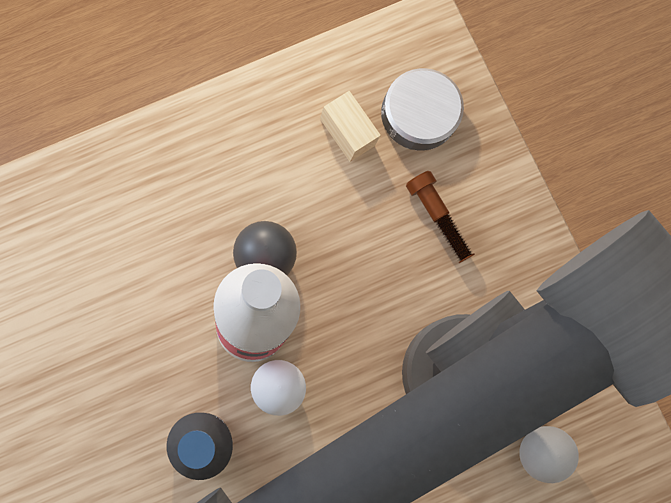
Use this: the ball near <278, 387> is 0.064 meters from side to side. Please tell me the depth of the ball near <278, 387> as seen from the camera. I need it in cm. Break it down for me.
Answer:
True span: about 6.4 cm (as stated)
Endpoints: (251, 387), (305, 387)
Span in the image = 305 - 251 = 54 px
Focal length: about 940 px
Distance from the camera = focal length * true span / span in the image = 940 * 6.4 / 54 = 111.4 cm
